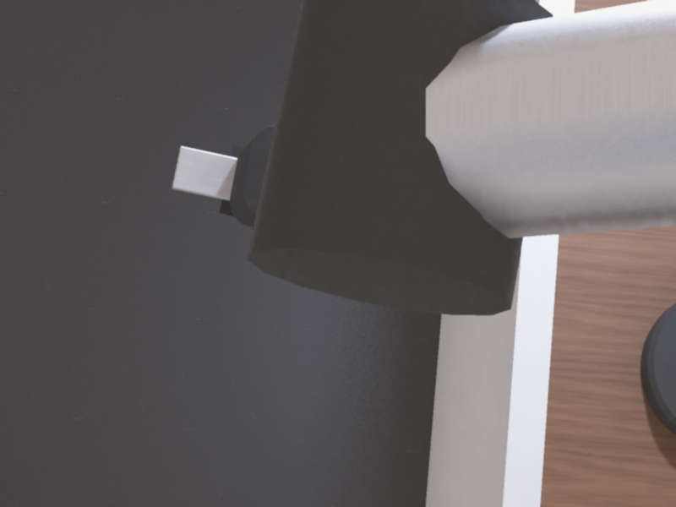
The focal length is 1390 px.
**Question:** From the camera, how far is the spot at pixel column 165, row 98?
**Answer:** The distance between the lens and the spot at pixel column 165, row 98 is 80.5 inches.

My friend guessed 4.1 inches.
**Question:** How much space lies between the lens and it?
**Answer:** Measured from the camera, the spot at pixel column 165, row 98 is 80.5 inches away.

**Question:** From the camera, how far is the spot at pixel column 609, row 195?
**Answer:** The depth of the spot at pixel column 609, row 195 is 16.2 inches.

